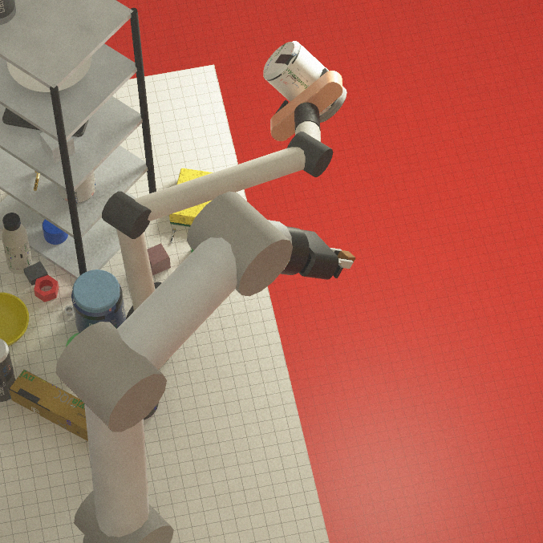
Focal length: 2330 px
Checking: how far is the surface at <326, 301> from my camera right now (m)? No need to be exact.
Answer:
4.9 m
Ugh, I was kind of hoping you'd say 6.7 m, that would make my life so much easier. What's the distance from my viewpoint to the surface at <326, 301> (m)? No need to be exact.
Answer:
4.9 m
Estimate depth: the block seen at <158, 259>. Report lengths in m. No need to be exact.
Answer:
4.1 m
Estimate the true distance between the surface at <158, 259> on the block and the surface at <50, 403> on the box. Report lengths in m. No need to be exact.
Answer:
0.3 m
